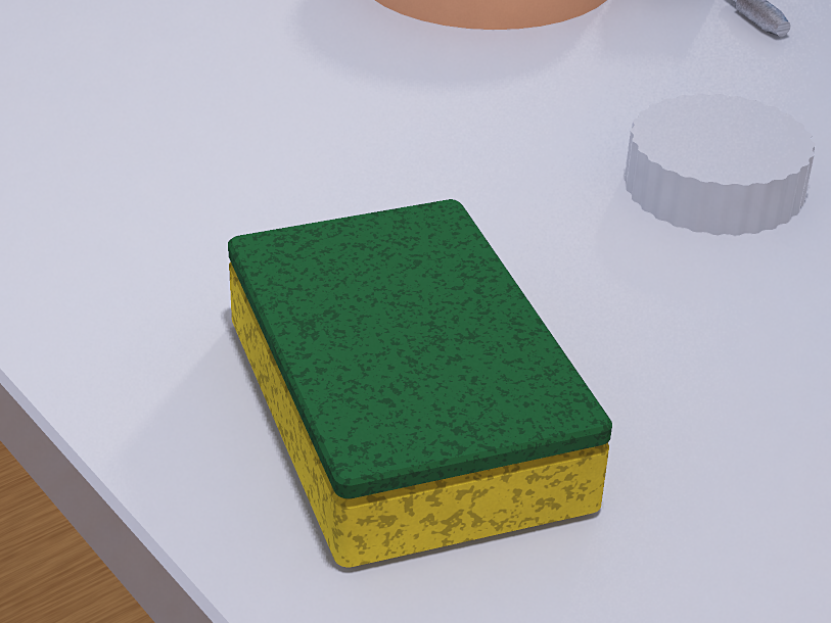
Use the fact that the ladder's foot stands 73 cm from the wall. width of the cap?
5 cm

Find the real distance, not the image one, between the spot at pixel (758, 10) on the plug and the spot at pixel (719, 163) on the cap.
13 cm

